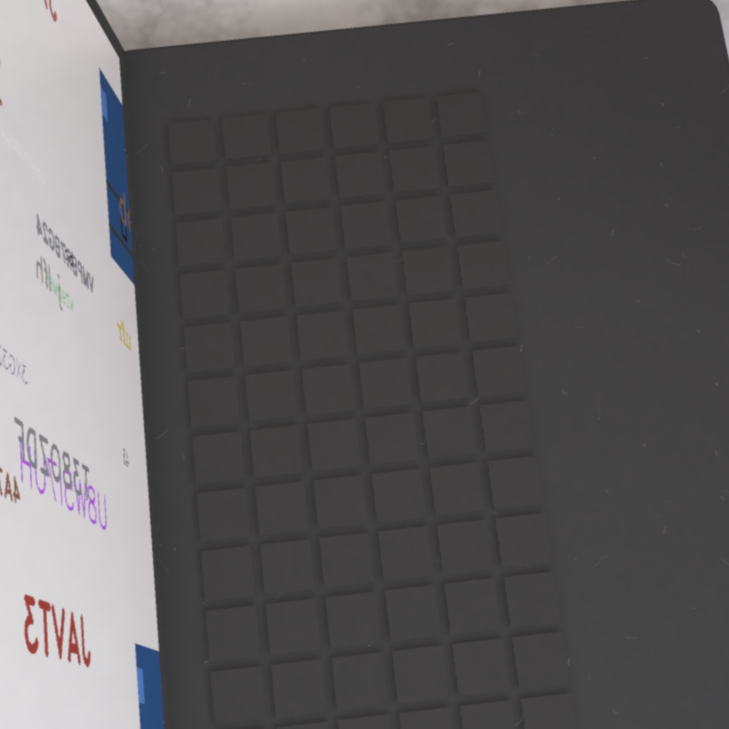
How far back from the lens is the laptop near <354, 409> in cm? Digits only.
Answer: 46.3
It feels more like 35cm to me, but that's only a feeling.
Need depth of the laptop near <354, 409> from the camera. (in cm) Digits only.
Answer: 46.3
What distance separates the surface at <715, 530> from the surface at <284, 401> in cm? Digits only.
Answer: 14.6
